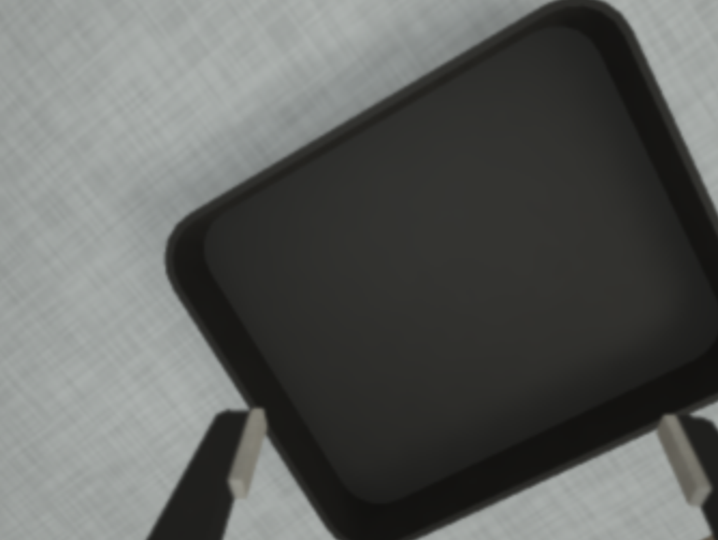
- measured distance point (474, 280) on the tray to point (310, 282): 2.8 inches
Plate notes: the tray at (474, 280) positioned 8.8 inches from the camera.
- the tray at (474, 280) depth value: 8.8 inches
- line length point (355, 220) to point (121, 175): 4.2 inches
